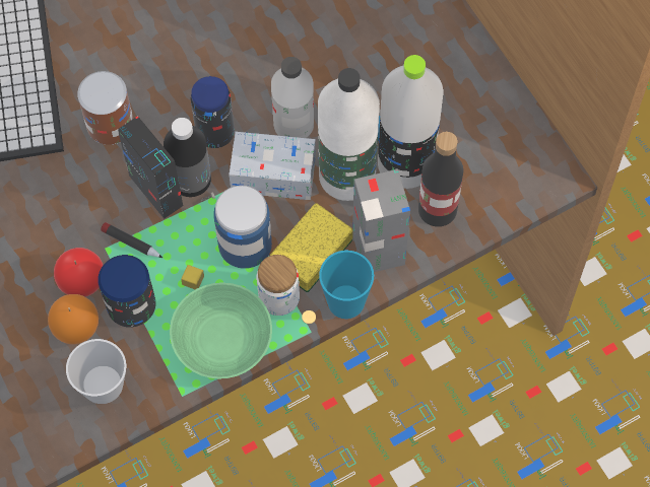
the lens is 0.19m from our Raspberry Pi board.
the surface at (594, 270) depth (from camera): 3.31m
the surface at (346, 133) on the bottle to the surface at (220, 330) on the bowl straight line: 0.36m
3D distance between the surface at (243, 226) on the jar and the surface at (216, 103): 0.21m
